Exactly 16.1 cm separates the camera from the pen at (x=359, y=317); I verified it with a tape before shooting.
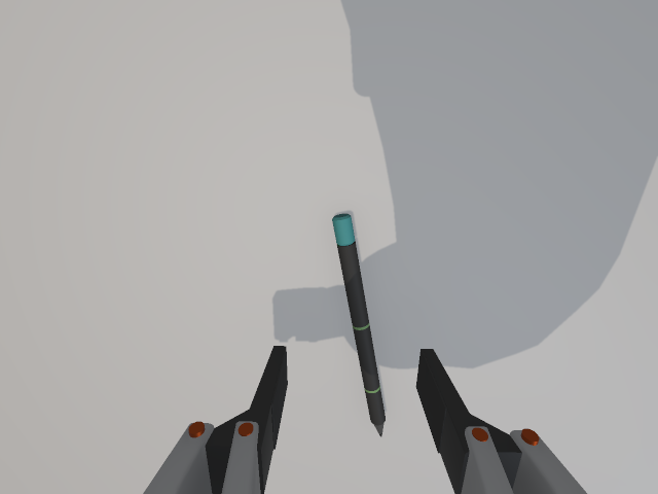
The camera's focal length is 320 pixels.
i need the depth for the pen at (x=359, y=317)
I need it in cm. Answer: 16.1 cm
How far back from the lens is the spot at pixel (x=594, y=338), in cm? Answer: 18 cm
